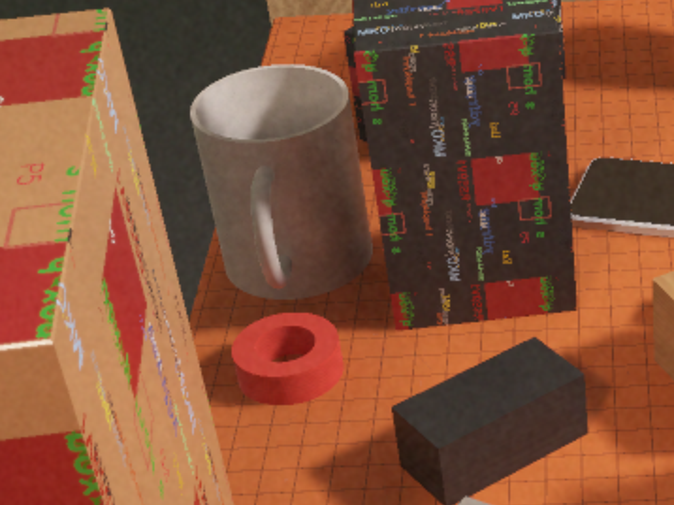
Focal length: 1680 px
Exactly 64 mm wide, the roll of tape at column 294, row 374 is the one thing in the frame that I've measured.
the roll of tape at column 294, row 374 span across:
64 mm
